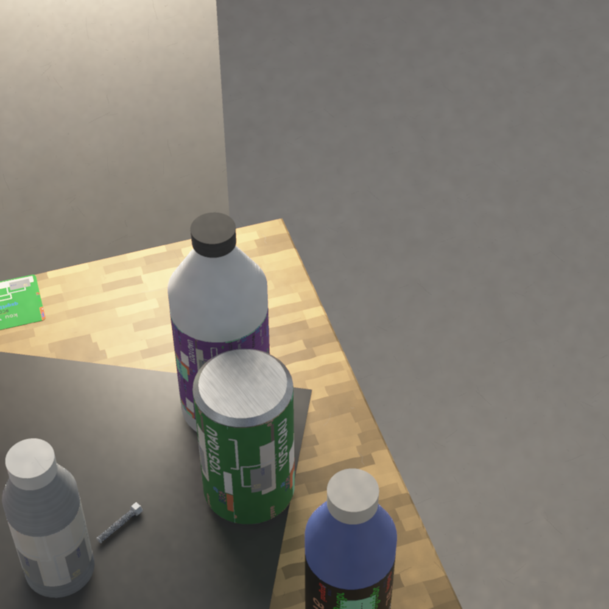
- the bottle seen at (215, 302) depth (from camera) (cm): 84.8
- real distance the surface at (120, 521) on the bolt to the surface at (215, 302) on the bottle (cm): 17.5
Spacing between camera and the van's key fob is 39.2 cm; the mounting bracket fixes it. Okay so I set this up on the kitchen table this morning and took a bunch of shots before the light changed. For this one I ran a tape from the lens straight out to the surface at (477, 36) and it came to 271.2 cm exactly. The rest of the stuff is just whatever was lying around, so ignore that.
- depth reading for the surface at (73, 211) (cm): 128.6
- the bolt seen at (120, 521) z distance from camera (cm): 84.9
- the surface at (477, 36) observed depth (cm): 271.2
